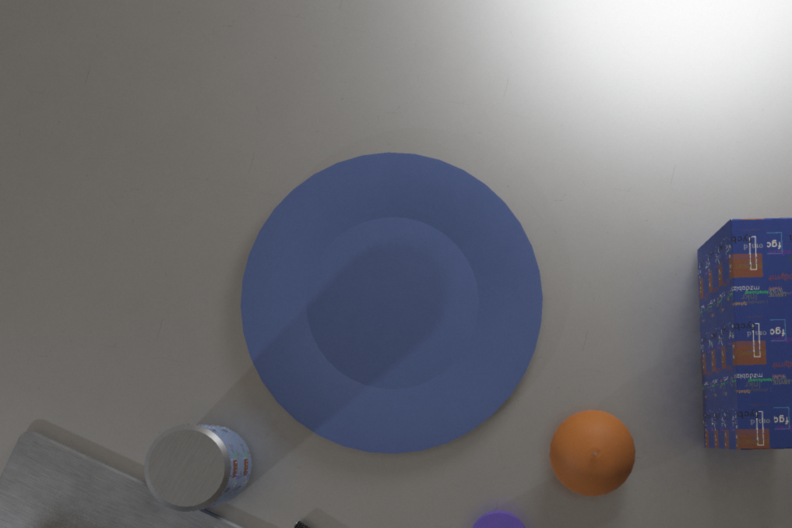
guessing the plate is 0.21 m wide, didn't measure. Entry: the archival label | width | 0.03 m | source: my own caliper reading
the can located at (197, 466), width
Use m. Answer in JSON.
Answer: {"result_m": 0.06}
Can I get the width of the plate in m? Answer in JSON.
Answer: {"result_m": 0.25}
